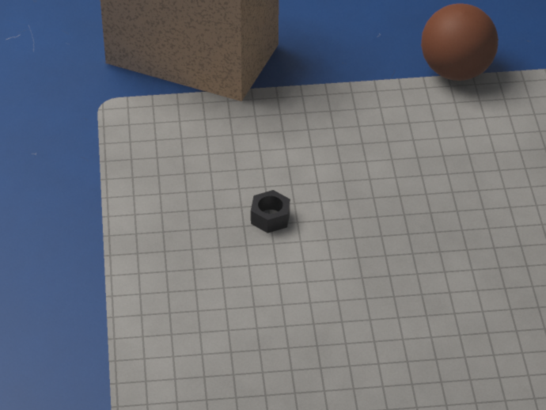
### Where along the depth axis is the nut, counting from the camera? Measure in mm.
around 870 mm

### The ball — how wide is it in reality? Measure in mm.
around 42 mm

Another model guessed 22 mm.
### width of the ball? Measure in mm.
around 42 mm

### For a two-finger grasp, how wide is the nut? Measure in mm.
around 20 mm

